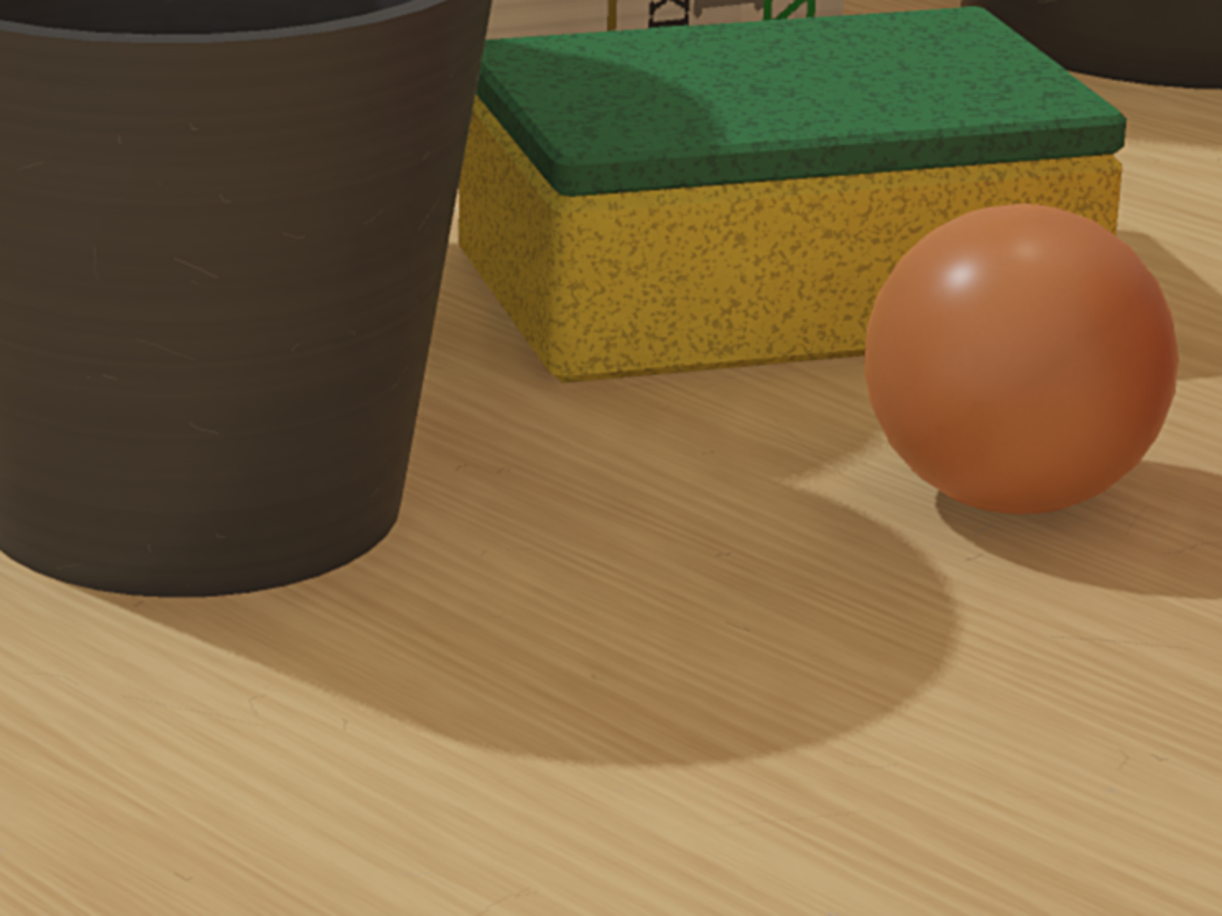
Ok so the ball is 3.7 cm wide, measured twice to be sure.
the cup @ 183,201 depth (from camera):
37.5 cm
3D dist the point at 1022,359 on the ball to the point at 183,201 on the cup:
10.2 cm
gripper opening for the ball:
3.7 cm
